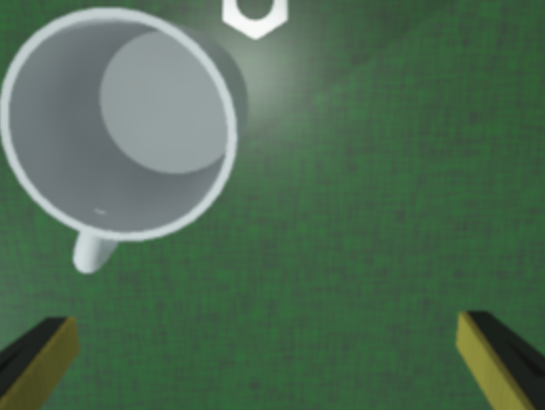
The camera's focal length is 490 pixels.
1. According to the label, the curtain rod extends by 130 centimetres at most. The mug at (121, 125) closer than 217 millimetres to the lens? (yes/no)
no
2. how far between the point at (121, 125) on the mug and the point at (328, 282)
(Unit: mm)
158 millimetres
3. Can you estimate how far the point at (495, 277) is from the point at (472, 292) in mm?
18 millimetres
